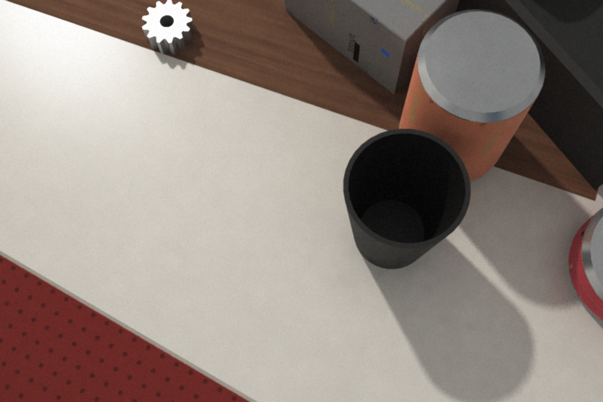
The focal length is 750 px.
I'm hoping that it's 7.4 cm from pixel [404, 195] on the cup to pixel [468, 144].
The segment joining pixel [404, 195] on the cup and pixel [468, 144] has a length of 6.9 cm.
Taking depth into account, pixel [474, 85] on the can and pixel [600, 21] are 19.6 cm apart.
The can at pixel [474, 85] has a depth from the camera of 42.9 cm.
